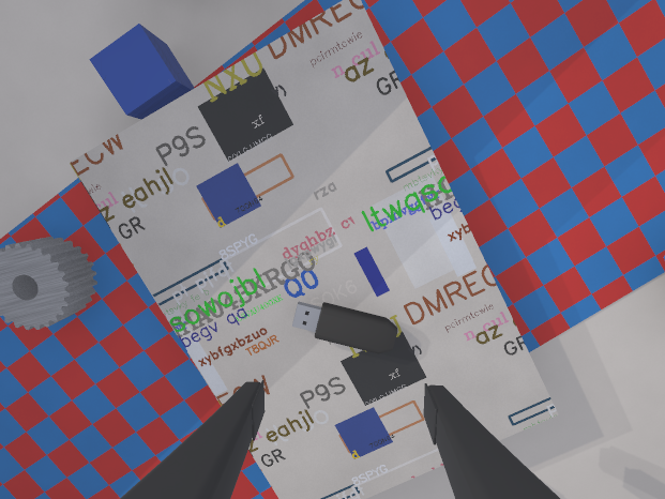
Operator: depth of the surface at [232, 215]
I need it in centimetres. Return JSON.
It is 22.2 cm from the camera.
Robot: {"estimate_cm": 22.2}
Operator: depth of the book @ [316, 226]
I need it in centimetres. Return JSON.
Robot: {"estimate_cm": 22.2}
